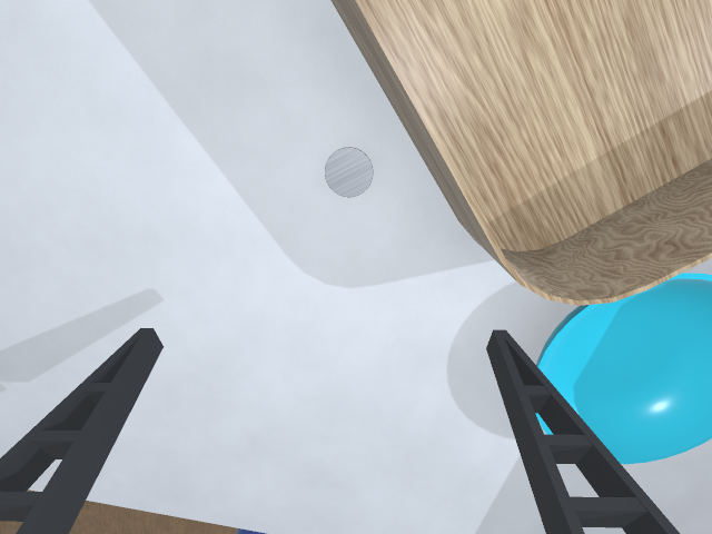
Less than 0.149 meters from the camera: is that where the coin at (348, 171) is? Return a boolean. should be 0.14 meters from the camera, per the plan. false
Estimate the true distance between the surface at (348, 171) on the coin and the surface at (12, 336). ~0.234 meters
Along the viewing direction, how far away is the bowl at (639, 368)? ~0.217 meters
